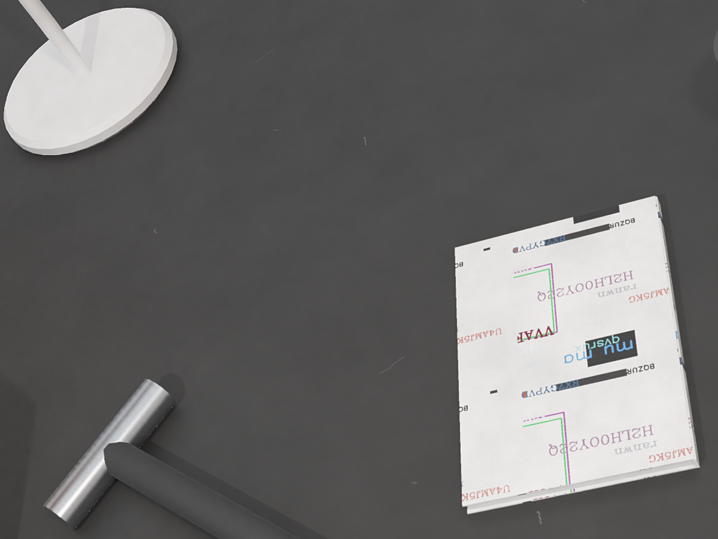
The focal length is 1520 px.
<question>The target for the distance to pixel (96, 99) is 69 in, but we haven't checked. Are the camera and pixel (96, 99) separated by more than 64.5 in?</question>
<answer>No</answer>
